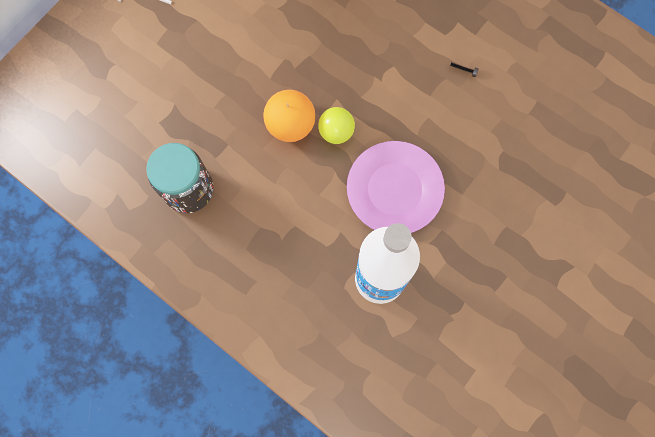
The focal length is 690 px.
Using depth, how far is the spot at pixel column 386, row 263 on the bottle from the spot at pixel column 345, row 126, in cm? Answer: 30.6cm
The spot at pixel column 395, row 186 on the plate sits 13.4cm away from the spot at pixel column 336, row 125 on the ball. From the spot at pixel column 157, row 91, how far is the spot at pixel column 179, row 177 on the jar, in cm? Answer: 22.5cm
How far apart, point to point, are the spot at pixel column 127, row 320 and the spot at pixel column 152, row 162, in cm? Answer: 98.5cm
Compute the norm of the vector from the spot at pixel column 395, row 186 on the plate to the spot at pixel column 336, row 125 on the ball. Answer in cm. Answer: 13.4cm
